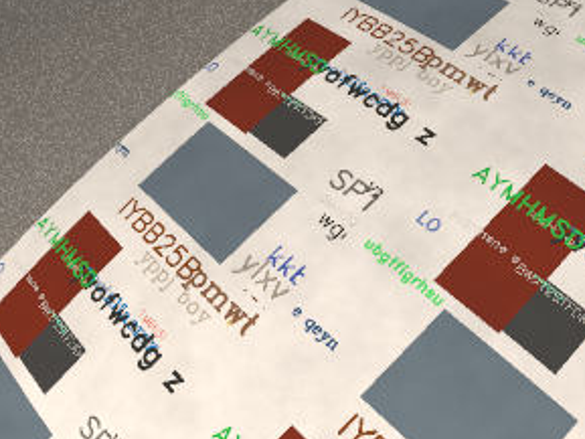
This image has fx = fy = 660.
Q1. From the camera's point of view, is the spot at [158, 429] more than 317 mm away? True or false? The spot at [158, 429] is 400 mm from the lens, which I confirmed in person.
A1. True.

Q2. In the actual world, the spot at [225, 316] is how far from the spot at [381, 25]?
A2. 271 mm.

